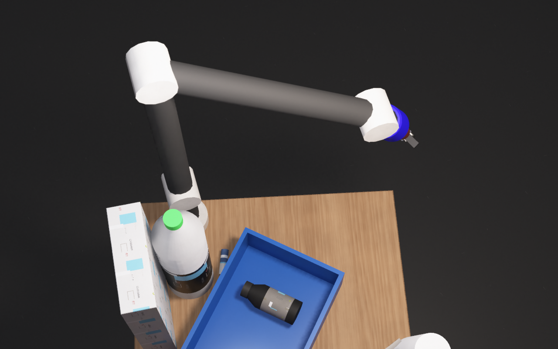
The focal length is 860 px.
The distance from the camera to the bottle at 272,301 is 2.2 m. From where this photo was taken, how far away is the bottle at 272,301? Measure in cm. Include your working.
Distance from the camera = 220.0 cm (your figure)
So the depth is 220.0 cm.
